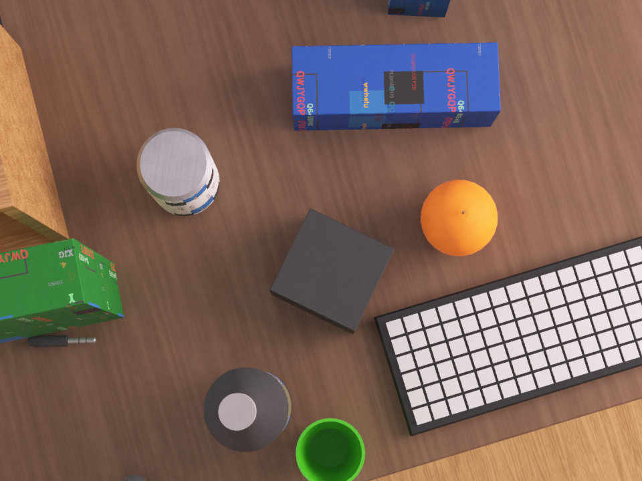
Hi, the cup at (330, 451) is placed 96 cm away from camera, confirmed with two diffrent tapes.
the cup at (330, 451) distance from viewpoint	96 cm
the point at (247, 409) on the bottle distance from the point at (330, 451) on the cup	23.5 cm
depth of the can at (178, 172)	90.6 cm
